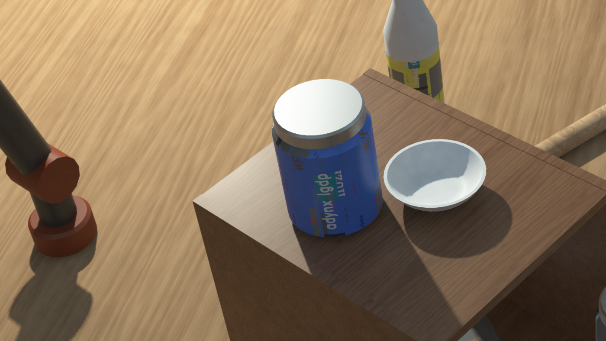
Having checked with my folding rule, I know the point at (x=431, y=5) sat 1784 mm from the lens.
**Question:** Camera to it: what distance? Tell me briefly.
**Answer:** Using the given value, 1784 mm.

